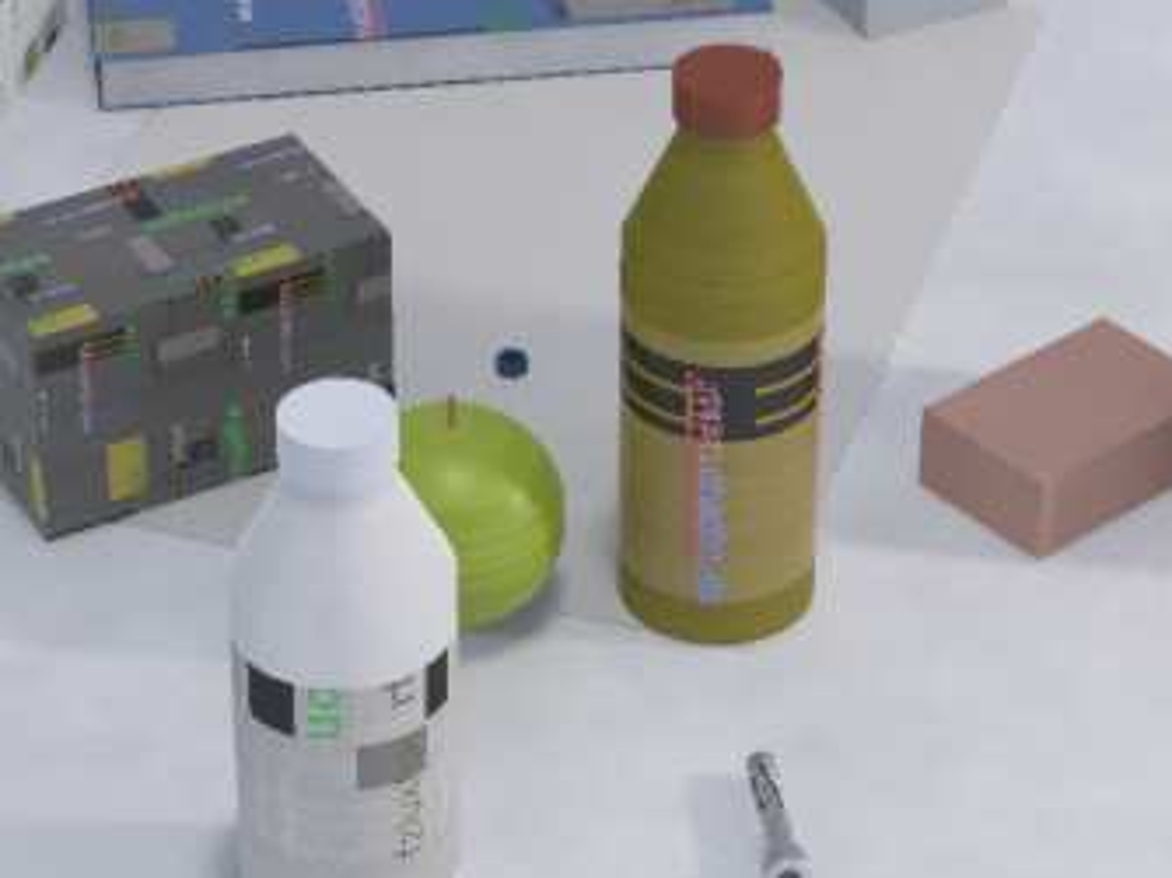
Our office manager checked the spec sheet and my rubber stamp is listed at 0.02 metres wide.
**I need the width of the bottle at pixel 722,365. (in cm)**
5.6 cm

